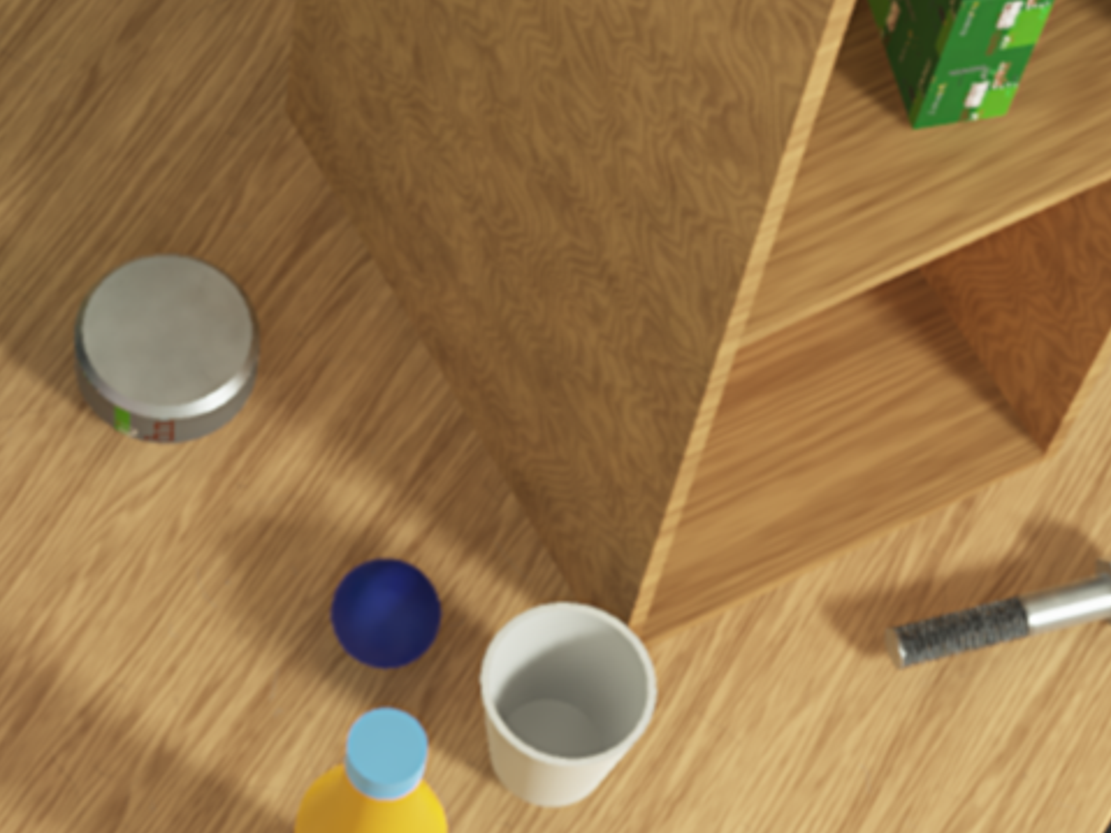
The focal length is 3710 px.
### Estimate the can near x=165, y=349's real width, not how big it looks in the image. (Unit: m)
0.08m

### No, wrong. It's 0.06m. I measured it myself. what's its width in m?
0.06m

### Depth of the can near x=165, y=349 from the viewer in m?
1.22m

